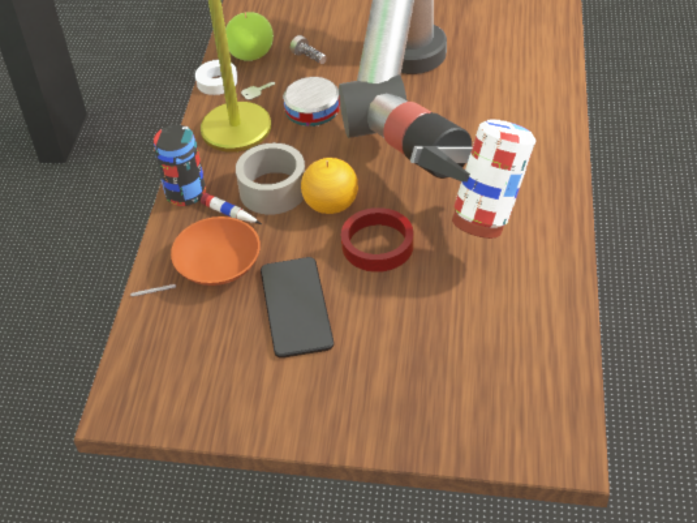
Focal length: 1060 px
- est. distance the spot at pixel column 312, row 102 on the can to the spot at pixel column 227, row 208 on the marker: 0.23 m
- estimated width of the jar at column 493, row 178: 0.07 m
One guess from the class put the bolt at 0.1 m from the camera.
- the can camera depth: 1.61 m
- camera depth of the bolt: 1.73 m
